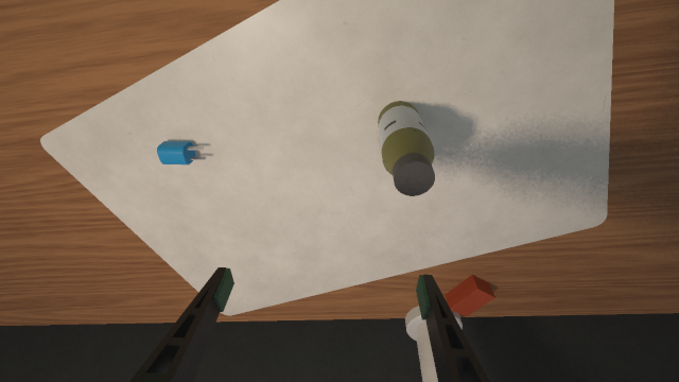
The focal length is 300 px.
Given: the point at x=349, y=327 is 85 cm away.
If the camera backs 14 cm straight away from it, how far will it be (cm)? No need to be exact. 99 cm
